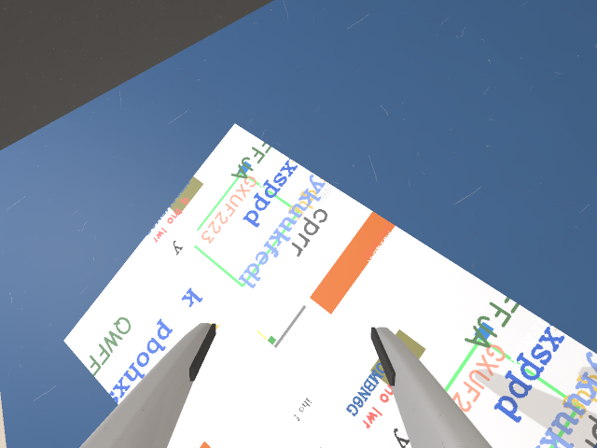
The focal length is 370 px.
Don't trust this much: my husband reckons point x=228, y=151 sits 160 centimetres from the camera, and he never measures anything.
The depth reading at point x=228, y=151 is 28.9 centimetres.
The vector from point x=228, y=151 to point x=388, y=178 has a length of 12.4 centimetres.
